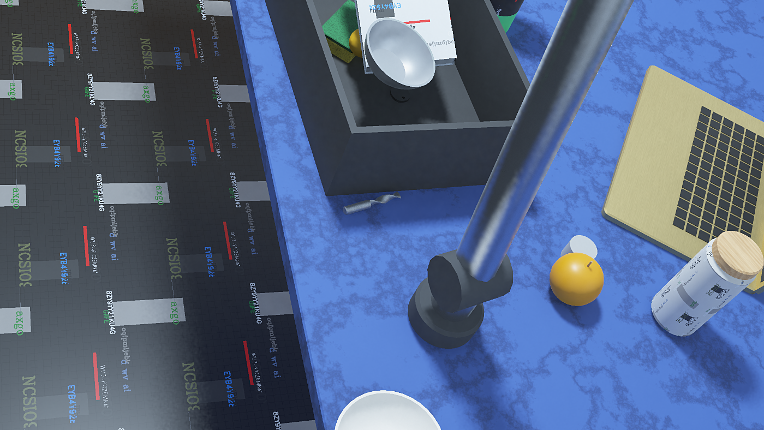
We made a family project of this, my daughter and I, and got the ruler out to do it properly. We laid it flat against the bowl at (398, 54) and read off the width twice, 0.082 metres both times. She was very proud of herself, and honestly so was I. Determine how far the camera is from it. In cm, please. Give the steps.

Real size = 8.2 cm (from the question)
Opposite edges: (369, 26), (426, 83)
Size in pixels = √((426 − 369)² + (83 − 26)²) = 81 px
Focal length ≈ 940 px
Depth = focal length × real size / size in pixels = 940 × 8.2 / 81 = 95.2 cm
